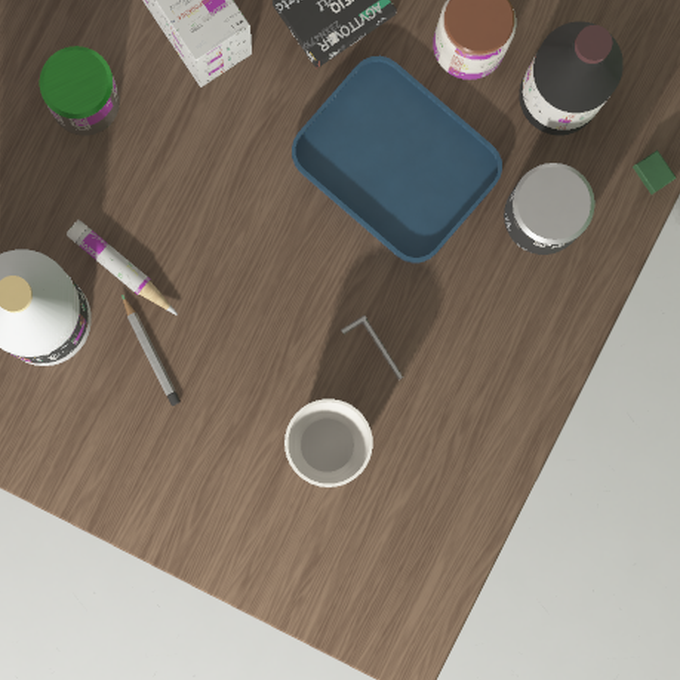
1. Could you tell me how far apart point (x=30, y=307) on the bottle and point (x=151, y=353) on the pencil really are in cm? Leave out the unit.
29
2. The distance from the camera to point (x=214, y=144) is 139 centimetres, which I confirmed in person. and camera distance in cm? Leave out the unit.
139
